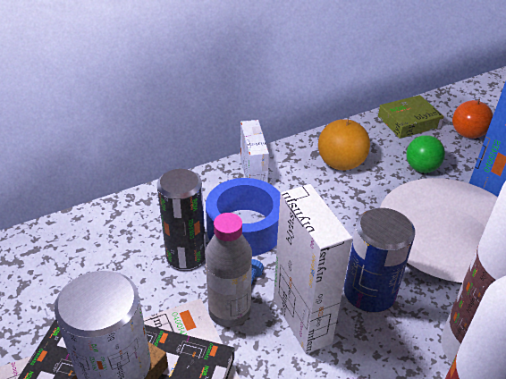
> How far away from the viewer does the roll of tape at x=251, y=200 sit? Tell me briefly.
Roughly 84.4 cm.
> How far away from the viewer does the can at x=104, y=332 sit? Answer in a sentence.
The camera is 50.4 cm from the can at x=104, y=332.
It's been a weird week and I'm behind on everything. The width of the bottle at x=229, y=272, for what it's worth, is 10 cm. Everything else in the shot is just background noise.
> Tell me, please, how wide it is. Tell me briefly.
10 cm
